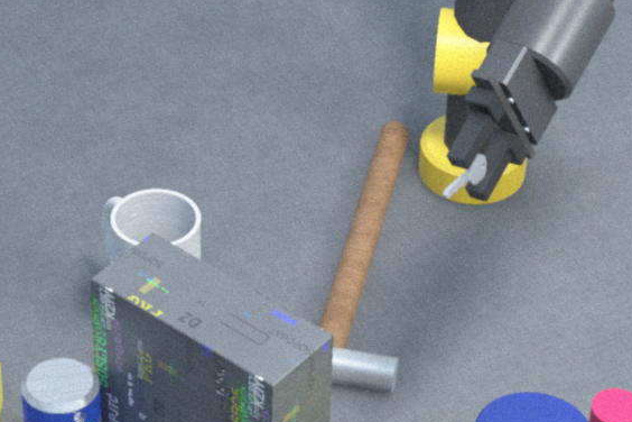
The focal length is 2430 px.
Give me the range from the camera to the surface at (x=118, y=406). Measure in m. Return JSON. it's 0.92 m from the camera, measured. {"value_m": 0.92}
